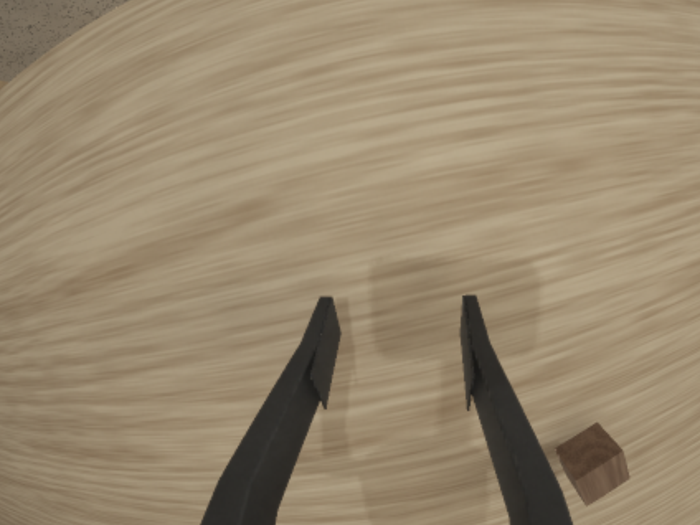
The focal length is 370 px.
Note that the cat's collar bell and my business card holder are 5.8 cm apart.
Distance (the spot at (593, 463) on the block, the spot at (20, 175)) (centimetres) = 33
